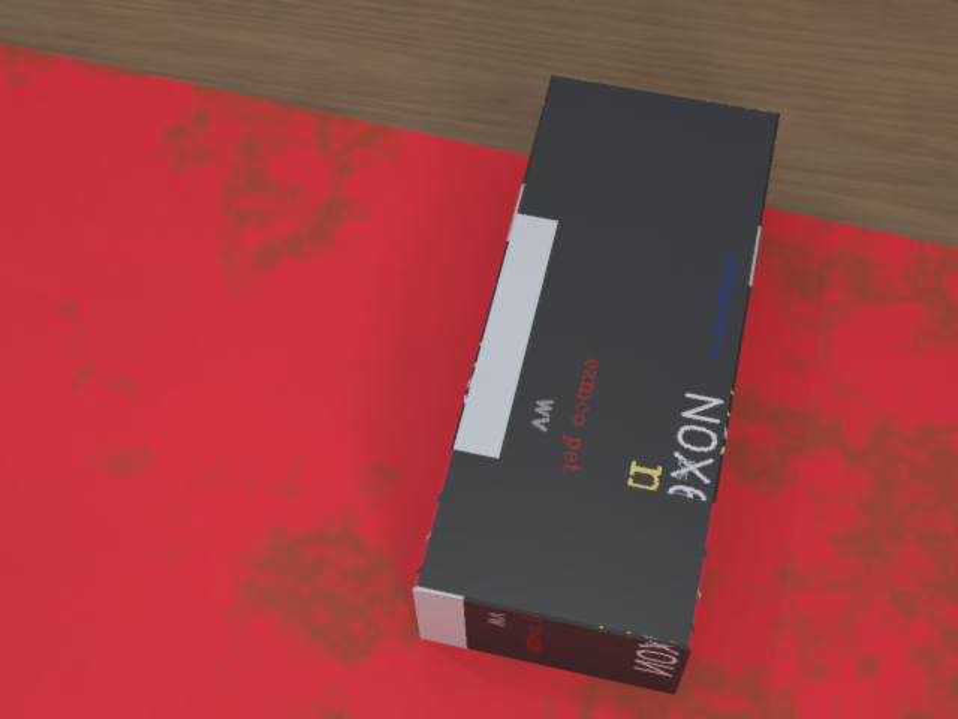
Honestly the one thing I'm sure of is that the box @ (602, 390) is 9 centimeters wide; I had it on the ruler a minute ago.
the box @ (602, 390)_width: 9 centimeters.
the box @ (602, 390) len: 22 centimeters.
